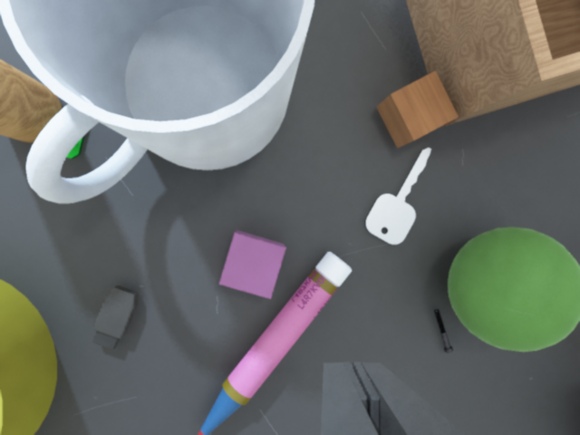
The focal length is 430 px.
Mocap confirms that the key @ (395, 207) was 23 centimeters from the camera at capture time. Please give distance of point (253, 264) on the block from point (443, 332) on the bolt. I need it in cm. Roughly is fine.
Straight line: 11 centimeters.
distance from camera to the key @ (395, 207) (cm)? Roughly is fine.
The depth is 23 centimeters.
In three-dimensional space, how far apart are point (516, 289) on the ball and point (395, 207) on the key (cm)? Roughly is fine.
It comes to 7 centimeters.
